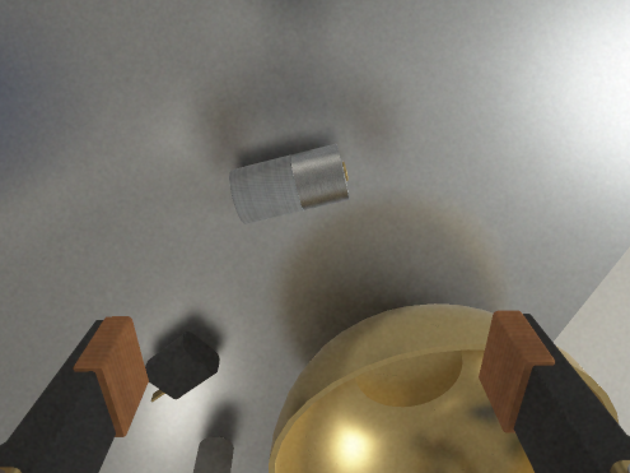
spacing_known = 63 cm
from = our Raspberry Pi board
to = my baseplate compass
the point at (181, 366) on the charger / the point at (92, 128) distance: 13.5 cm
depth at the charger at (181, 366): 24.6 cm
